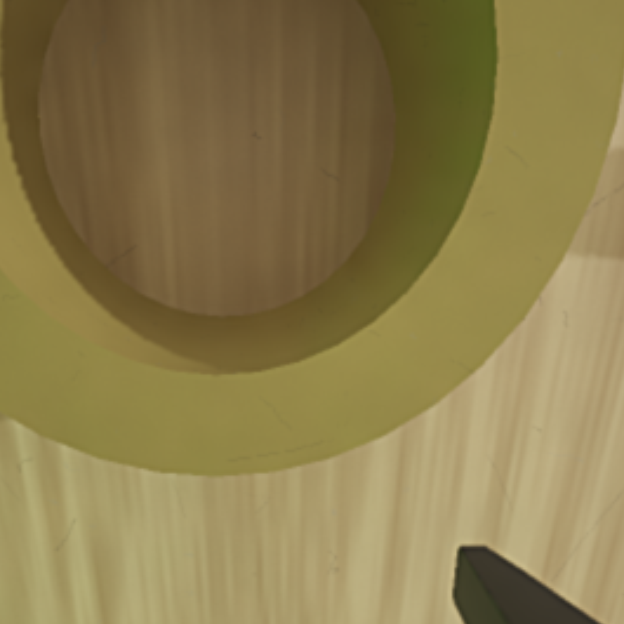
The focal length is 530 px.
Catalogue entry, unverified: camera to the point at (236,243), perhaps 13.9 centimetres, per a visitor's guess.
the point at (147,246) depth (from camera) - 12.4 centimetres
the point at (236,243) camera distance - 12.7 centimetres
